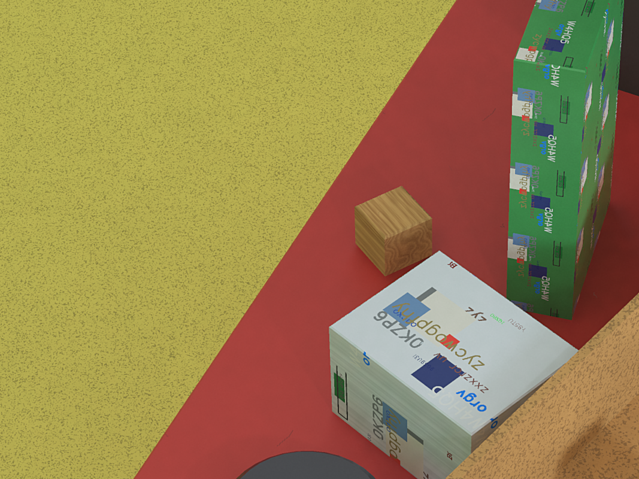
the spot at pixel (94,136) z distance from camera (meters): 2.46
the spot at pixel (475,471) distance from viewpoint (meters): 1.25
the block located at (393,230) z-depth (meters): 1.42
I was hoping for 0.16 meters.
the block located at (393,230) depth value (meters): 1.42
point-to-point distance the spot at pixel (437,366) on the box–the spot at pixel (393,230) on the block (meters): 0.14
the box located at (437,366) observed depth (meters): 1.3
